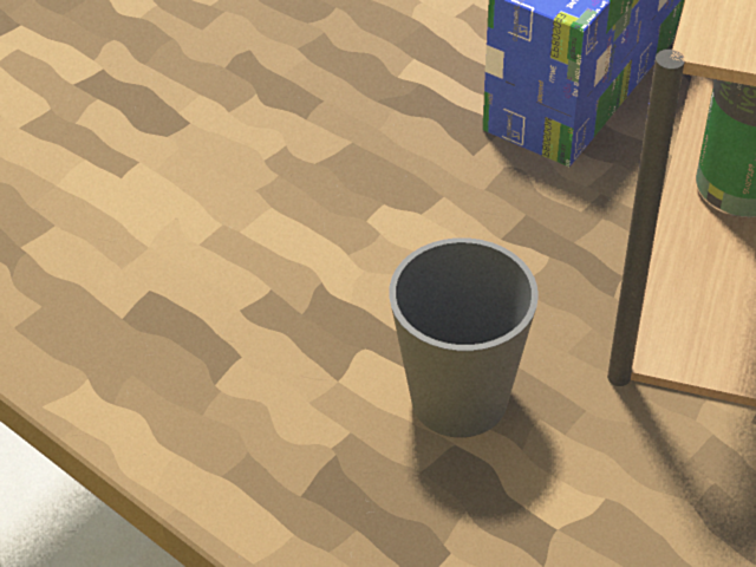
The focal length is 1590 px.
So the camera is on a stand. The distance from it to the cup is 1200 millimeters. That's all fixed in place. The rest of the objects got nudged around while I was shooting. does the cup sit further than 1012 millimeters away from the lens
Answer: Yep.
